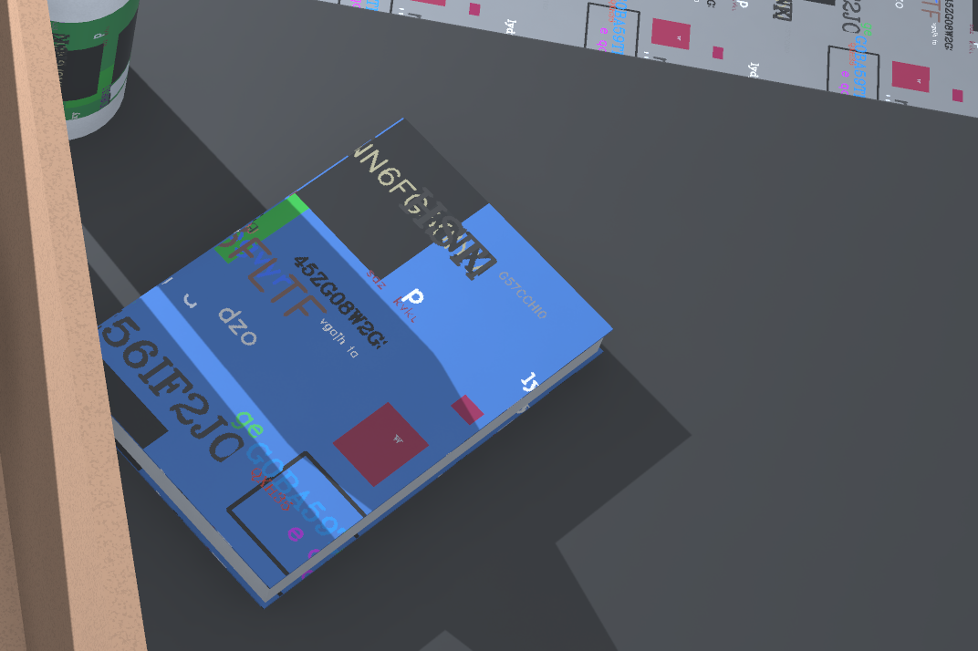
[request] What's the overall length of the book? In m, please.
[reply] 0.18 m
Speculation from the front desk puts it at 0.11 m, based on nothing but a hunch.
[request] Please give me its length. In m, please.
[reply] 0.18 m
